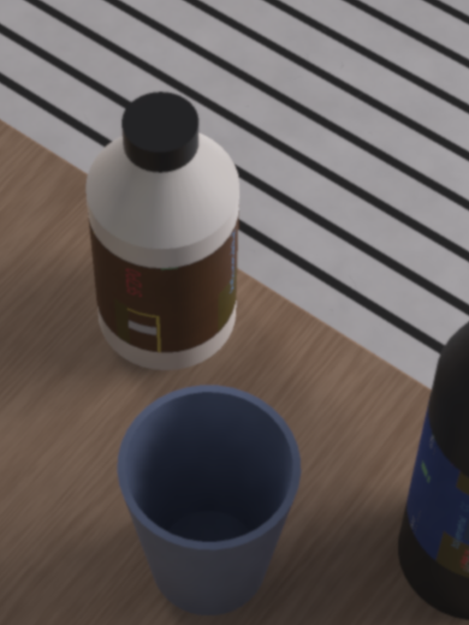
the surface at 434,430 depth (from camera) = 0.594 meters.
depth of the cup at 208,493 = 0.692 meters.
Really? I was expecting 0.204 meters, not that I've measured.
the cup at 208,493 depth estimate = 0.692 meters.
